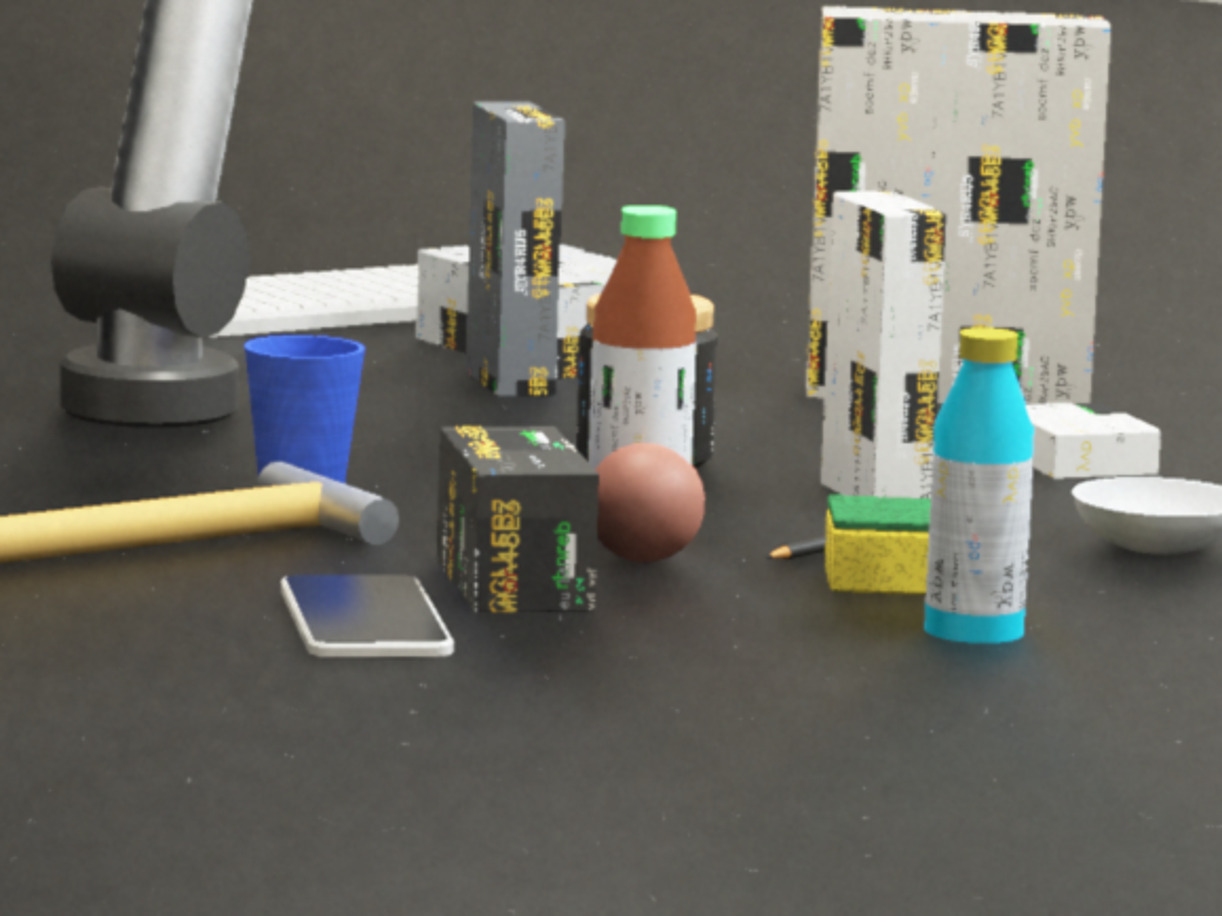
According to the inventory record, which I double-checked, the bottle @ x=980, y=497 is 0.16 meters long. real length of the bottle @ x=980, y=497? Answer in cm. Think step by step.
True size ≈ 16.0 cm (as stated)
So the length is 16.0 cm.
